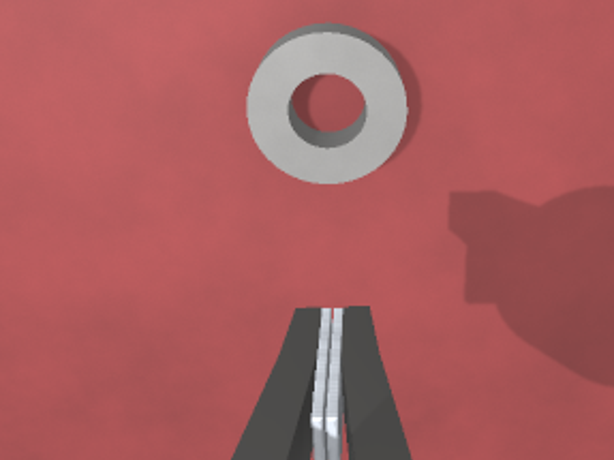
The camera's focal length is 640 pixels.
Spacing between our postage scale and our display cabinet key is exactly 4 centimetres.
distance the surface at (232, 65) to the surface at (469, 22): 10.1 centimetres.
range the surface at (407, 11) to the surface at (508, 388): 20.8 centimetres.
